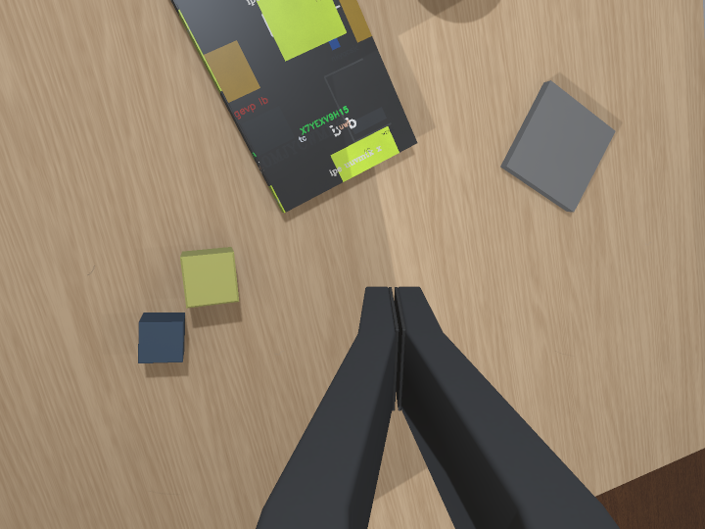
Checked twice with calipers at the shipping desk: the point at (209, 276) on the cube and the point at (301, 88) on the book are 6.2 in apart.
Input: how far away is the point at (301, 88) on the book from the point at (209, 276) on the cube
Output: 6.2 in.
